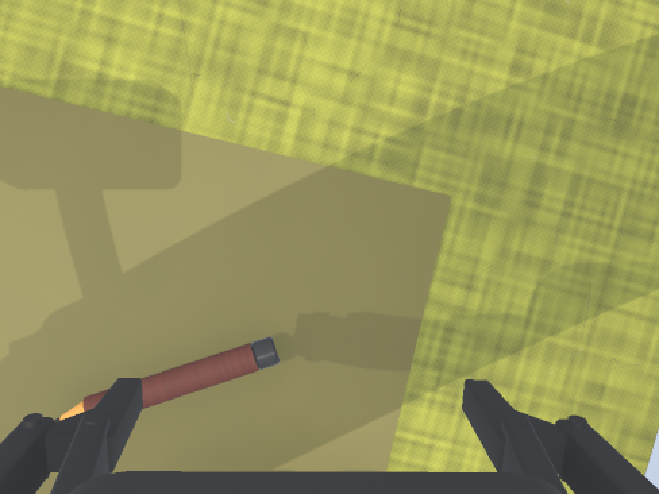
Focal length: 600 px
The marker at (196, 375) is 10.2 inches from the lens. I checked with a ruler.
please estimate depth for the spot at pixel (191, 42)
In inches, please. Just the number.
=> 10.6
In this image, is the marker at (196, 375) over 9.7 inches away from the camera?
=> Yes
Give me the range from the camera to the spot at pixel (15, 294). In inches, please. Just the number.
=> 10.2
